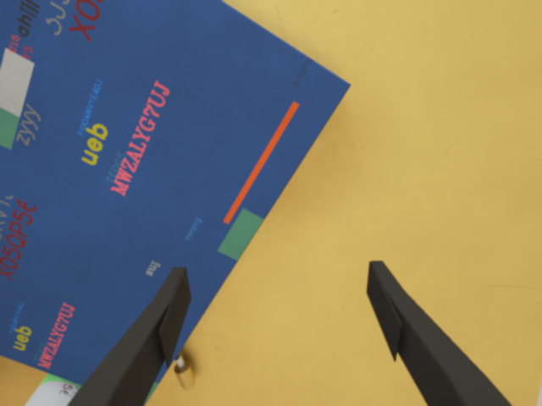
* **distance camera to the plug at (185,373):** 25cm.
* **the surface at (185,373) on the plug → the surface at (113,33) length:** 23cm.
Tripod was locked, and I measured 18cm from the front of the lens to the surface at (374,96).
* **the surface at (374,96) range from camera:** 18cm.
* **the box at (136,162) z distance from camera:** 17cm.
